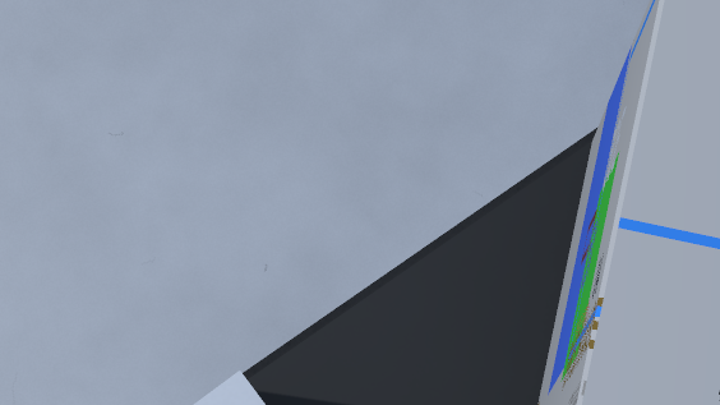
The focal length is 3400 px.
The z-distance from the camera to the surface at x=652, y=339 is 542 millimetres.
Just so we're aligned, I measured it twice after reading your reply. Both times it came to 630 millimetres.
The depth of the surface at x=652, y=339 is 630 millimetres.
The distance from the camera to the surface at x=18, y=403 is 1580 millimetres.
